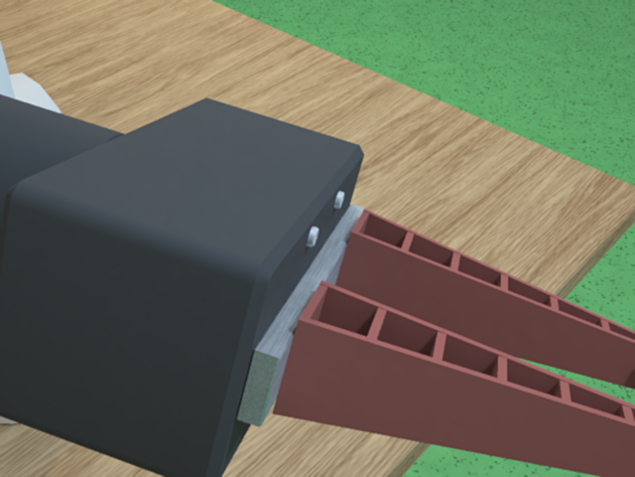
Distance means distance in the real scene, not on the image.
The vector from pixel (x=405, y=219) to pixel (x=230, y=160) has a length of 64.9cm.
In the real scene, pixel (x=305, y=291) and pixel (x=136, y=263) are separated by 5cm, point to point.
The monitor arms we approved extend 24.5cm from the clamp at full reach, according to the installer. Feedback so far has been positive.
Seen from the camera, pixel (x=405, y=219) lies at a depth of 86cm.
